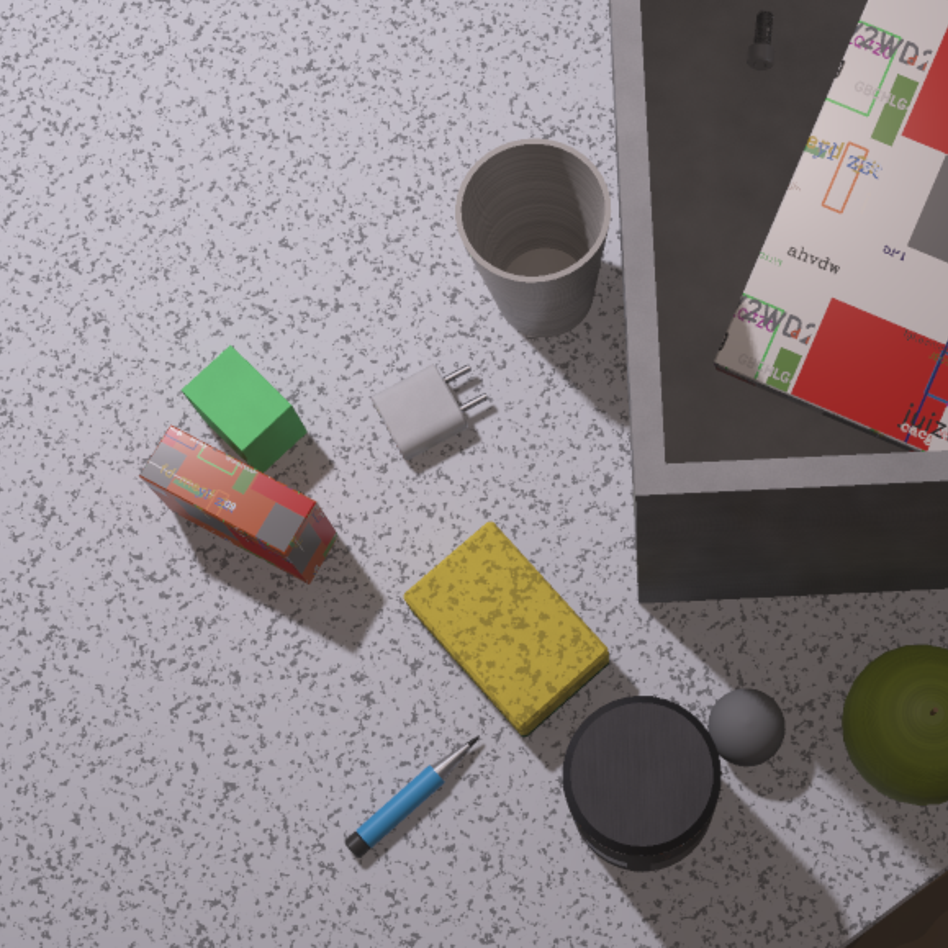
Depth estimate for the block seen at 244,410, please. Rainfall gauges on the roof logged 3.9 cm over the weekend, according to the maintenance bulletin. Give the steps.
Physical size ~ 3.7 cm
Endpoints: (219, 435), (269, 385)
Size in the image = sqrt((269 - 219)**2 + (435 - 385)**2) = 71 px
Focal length ~ 1890 px
Distance = focal length * physical size / size in the image = 1890 * 3.7 / 71 = 98.5 cm
